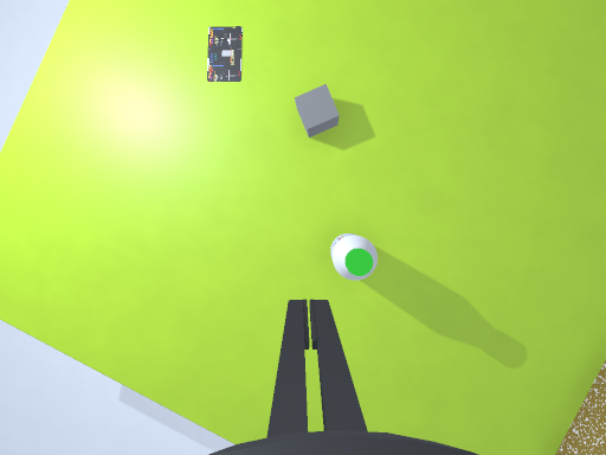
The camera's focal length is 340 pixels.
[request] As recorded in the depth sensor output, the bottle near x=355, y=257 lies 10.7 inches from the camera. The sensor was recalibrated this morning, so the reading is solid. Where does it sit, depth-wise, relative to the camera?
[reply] 10.7 inches
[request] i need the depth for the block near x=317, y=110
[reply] 13.8 inches
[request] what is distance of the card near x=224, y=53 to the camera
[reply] 15.4 inches
